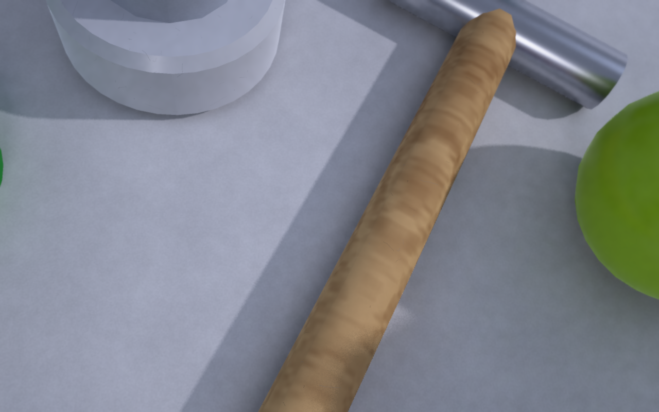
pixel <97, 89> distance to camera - 0.216 m
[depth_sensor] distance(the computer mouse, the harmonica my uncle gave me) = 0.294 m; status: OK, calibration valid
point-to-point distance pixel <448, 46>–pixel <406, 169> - 0.085 m
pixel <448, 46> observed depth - 0.261 m
